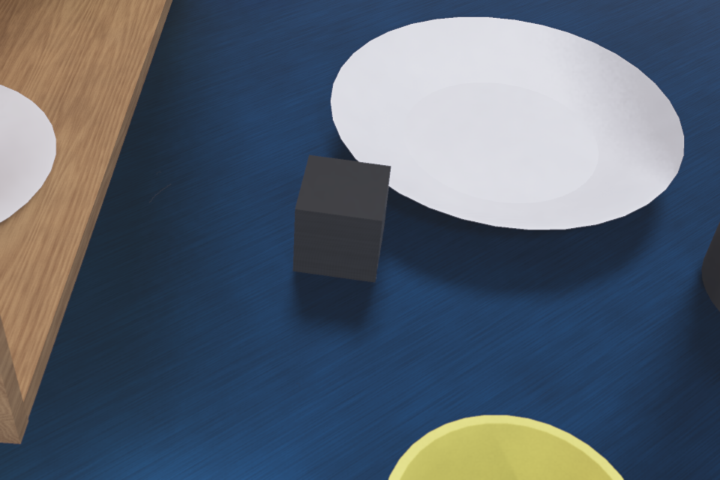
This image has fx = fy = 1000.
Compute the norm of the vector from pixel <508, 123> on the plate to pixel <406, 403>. approx. 213 mm
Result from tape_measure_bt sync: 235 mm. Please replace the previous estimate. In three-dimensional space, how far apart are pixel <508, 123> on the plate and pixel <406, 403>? 235 mm
